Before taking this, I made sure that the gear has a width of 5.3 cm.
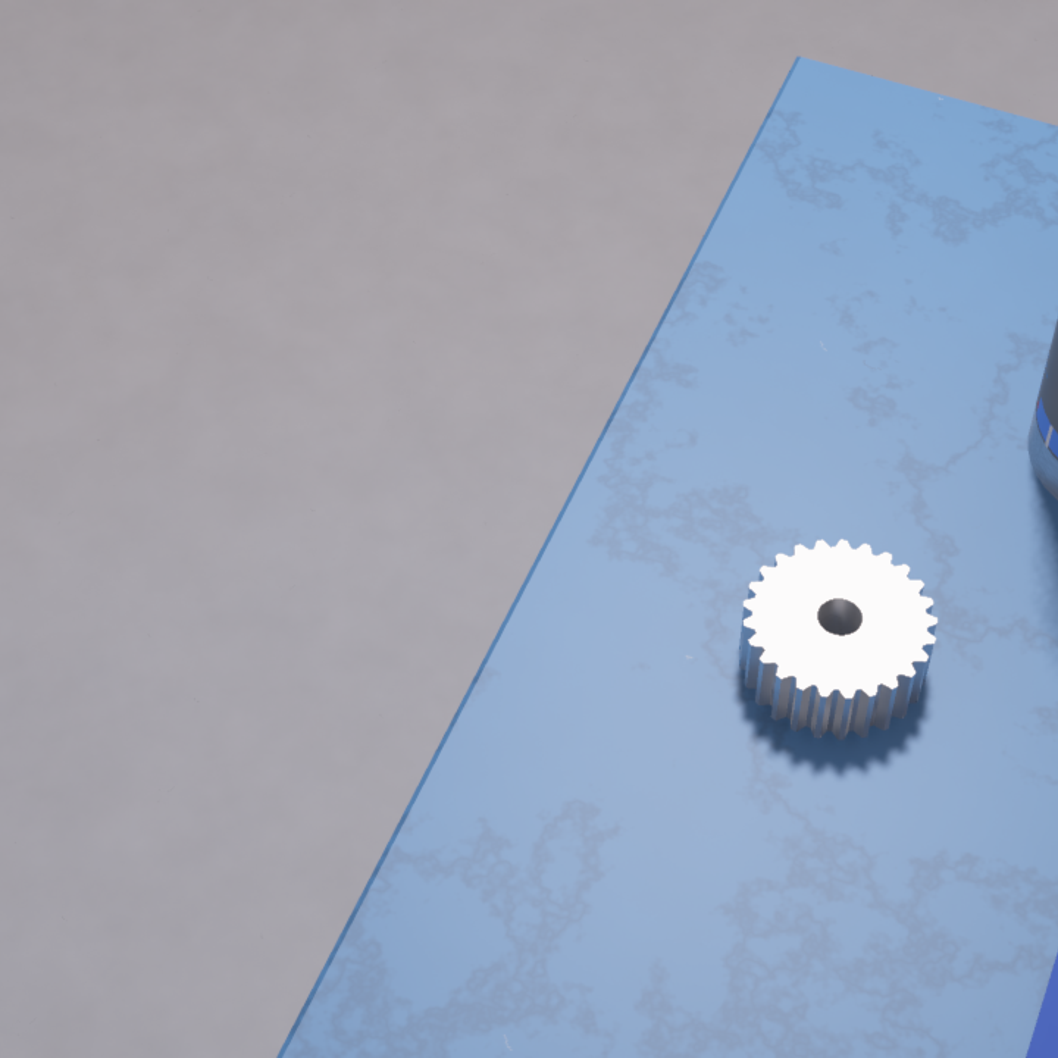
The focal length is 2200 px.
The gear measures 5.3 cm across.
